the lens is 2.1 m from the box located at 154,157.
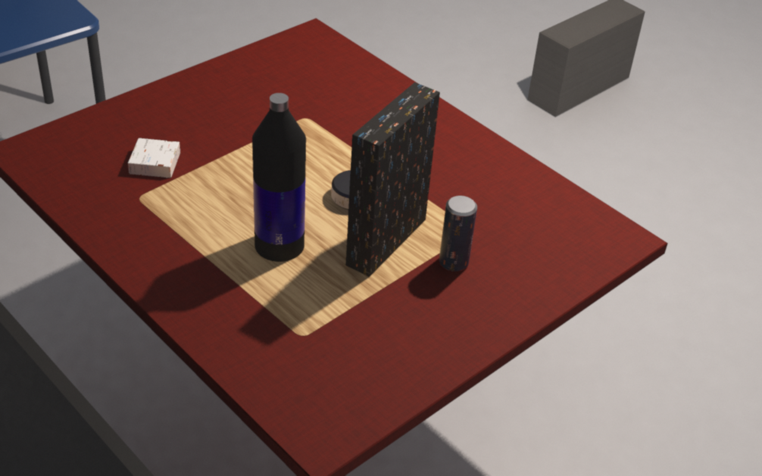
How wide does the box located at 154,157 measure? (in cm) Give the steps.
Depth = 210.0 cm (from the question)
Endpoints: (131, 155), (176, 160)
Size in the image = √((176 - 131)² + (160 - 155)²) = 45 px
Focal length ≈ 1090 px
Actual size = depth · size in the image / focal length = 210.0 · 45 / 1090 = 8.7 cm
